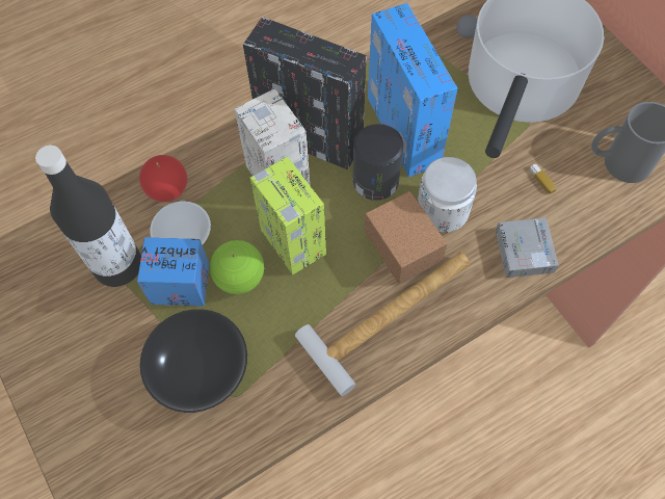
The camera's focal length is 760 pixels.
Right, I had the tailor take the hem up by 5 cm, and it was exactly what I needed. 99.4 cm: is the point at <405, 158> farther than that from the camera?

Yes.

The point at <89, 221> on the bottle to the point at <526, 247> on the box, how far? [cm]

62.3 cm.

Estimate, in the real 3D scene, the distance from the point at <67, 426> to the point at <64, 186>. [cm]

35 cm.

